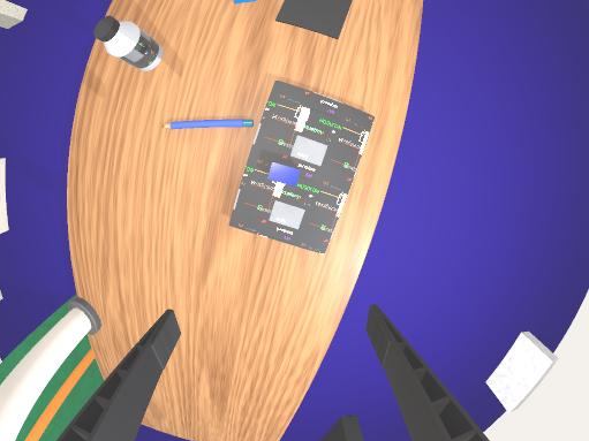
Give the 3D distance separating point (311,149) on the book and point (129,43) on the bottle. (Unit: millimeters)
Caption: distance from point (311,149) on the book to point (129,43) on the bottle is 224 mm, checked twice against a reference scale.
224 mm
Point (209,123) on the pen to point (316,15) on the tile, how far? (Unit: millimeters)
approximately 182 mm
